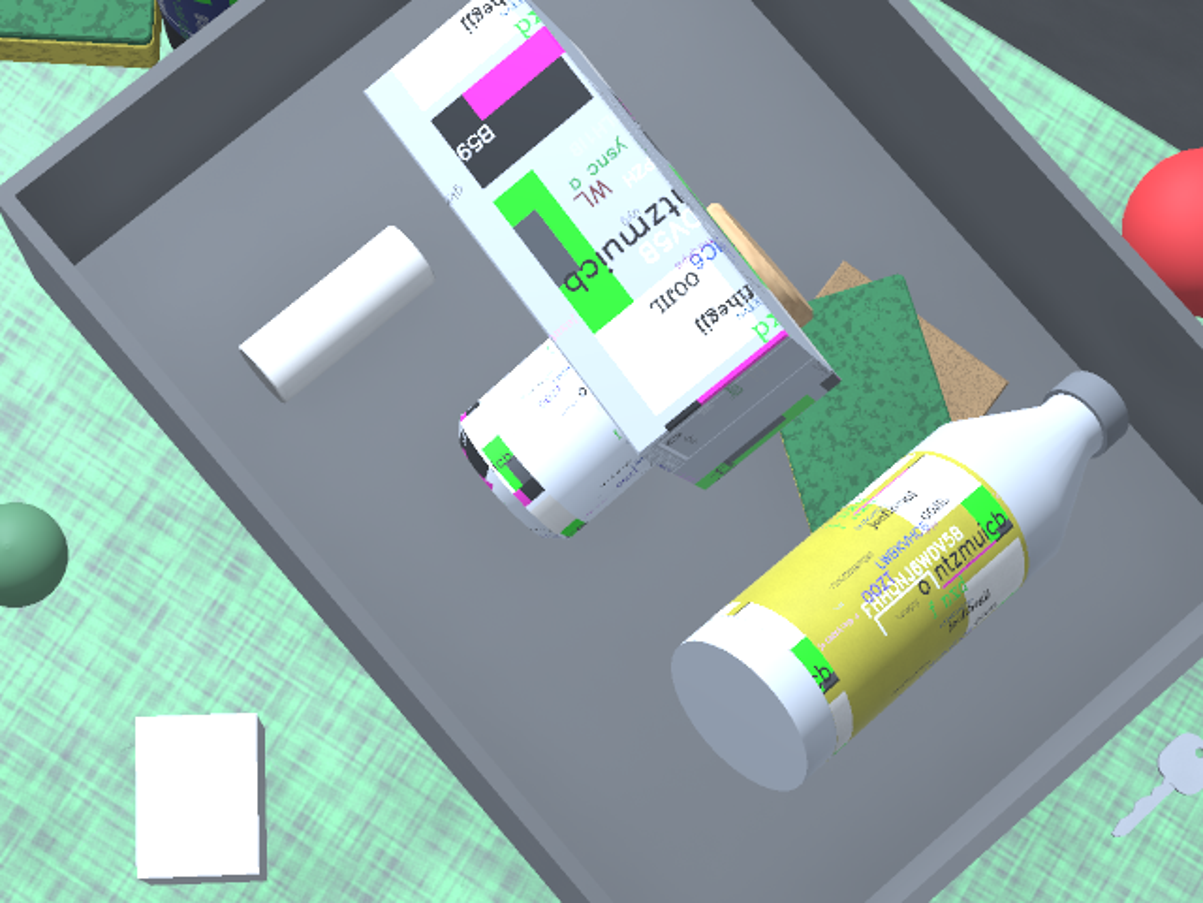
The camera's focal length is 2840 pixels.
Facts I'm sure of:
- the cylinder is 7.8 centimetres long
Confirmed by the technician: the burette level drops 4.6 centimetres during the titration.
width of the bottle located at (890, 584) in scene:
6 centimetres.
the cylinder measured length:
7.8 centimetres.
